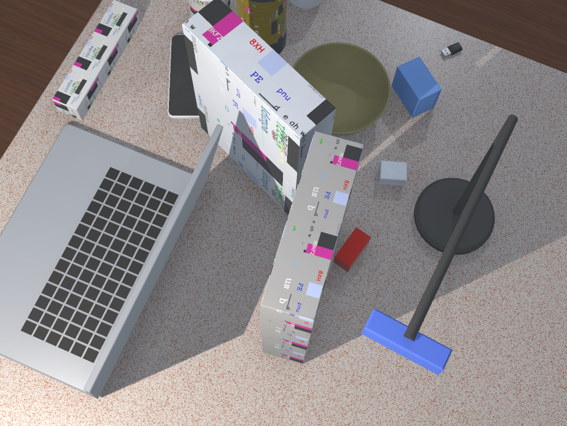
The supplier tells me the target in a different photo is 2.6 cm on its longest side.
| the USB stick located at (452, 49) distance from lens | 120.1 cm. |
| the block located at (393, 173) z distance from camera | 111.2 cm. |
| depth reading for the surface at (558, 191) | 113.2 cm. |
